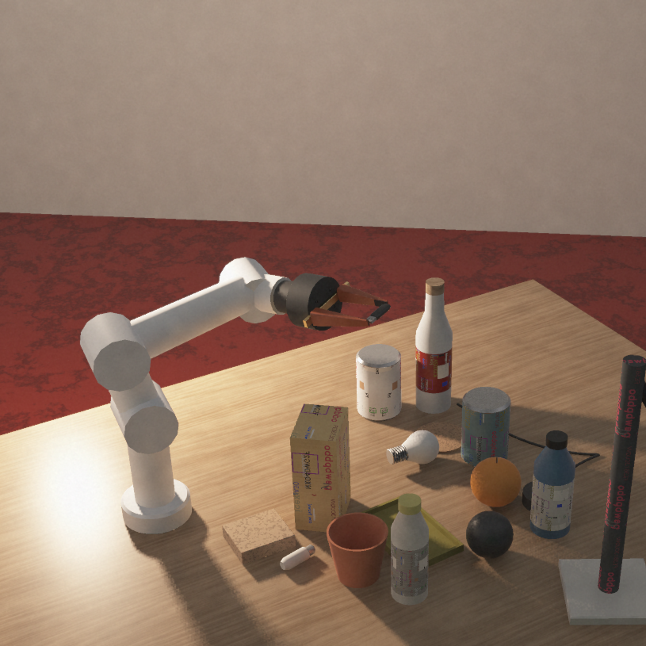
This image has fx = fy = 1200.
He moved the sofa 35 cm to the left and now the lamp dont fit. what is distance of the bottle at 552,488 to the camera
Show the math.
Actual size ≈ 5.7 cm
Opposite edges: (532, 483), (573, 486)
Apparent size = √((573 − 532)² + (486 − 483)²) = 41 px
Depth = focal length × actual size / apparent size = 1200 × 5.7 / 41 = 166.8 cm
